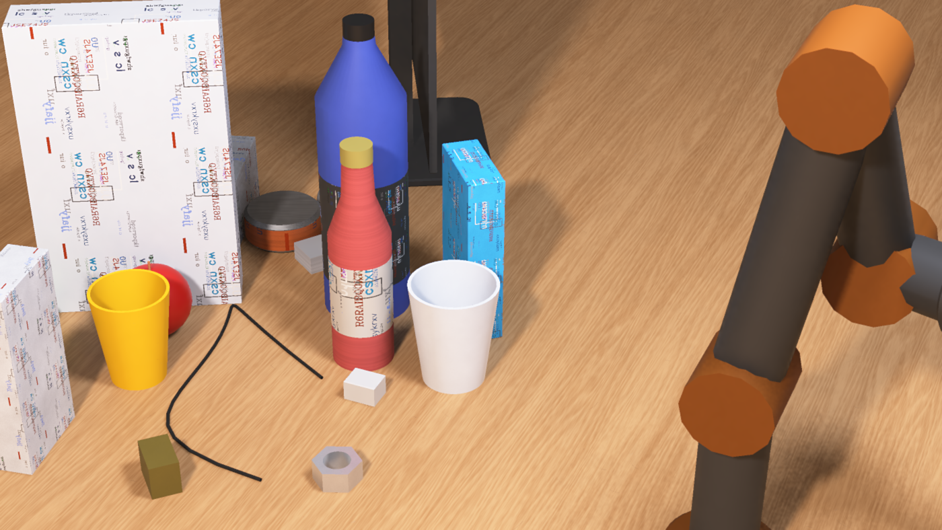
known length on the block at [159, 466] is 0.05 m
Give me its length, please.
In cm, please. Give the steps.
Physical span: about 5.0 cm (your figure)
There's nothing to calculate: the length is 5.0 cm.
